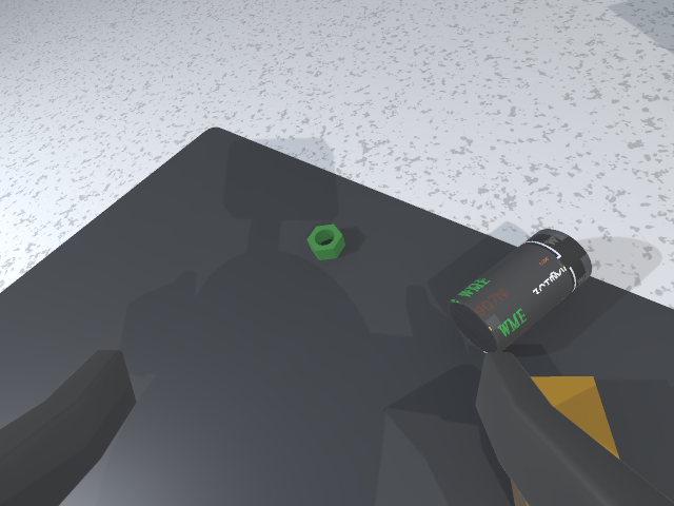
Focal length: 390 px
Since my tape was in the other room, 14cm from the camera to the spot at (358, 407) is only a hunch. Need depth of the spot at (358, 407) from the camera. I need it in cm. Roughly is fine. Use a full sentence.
The z-distance from the camera to the spot at (358, 407) is 15cm.
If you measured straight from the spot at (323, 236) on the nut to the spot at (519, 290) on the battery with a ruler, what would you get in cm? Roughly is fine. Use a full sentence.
As the crow flies, the spot at (323, 236) on the nut to the spot at (519, 290) on the battery is 10cm.
